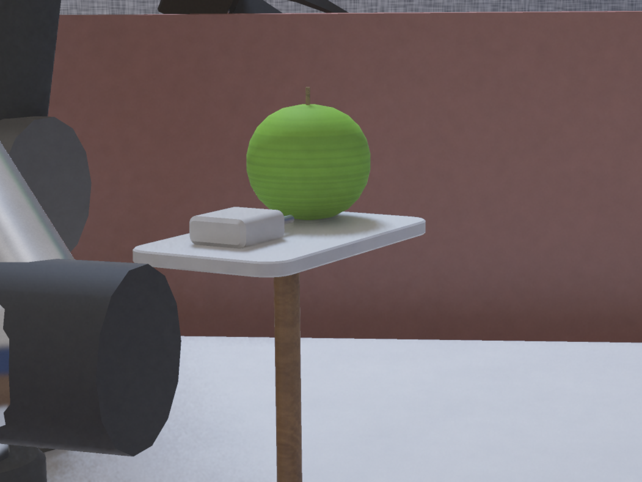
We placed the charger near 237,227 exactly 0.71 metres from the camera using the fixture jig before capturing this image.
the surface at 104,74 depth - 1.246 metres
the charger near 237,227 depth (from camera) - 0.71 metres
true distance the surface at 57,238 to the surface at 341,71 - 0.665 metres
